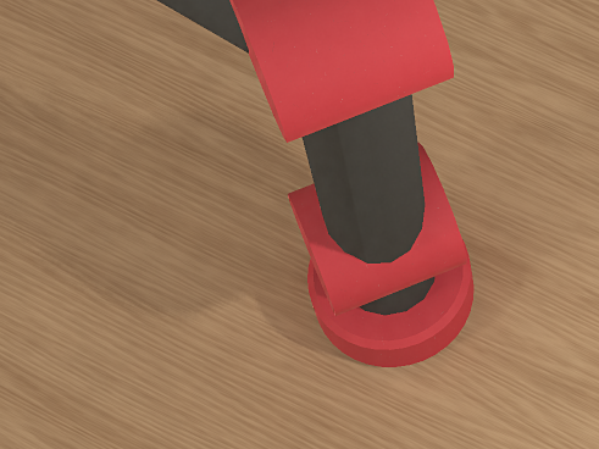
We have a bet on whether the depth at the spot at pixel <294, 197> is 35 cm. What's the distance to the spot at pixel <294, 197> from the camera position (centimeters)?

125cm

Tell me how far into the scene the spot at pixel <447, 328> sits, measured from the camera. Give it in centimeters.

131cm

